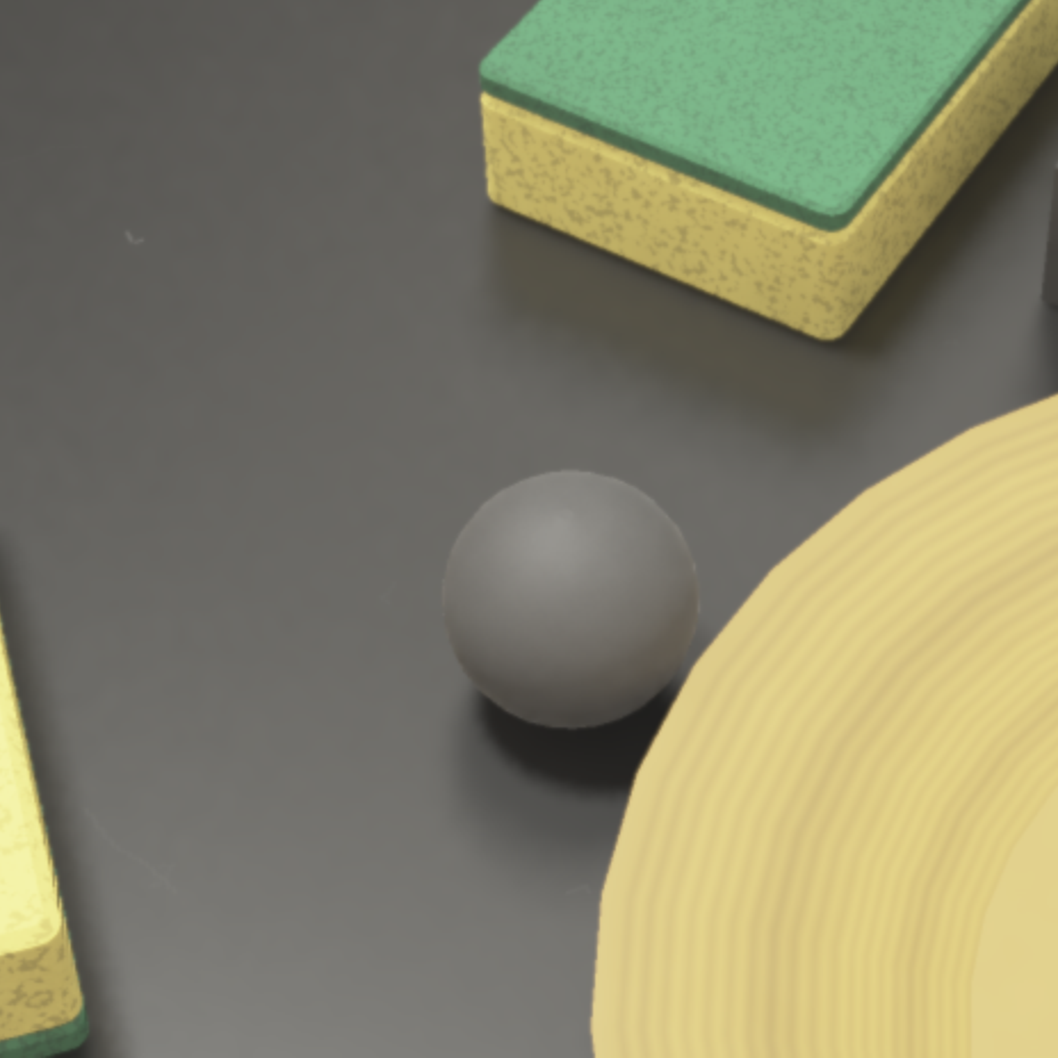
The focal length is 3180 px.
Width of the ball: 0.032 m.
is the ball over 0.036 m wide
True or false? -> False
